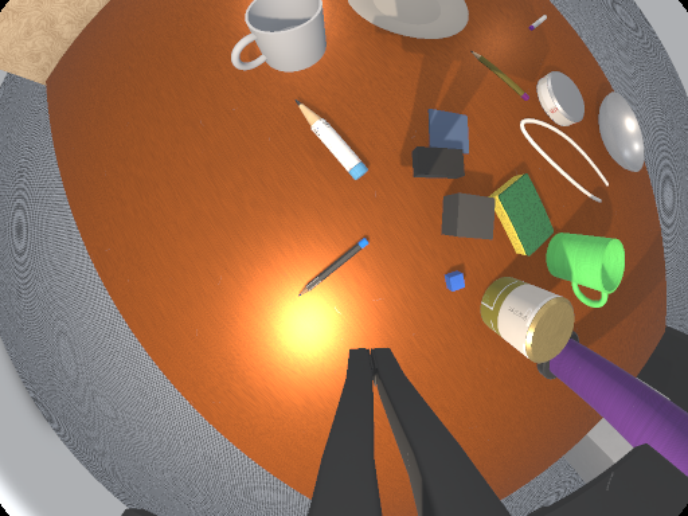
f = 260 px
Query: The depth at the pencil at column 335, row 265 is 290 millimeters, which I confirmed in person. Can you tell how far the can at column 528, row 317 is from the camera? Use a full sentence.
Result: The can at column 528, row 317 sits 206 millimeters from the camera.
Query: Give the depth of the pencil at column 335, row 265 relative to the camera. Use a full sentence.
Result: Relative to the camera, the pencil at column 335, row 265 sits at a depth of 290 millimeters.
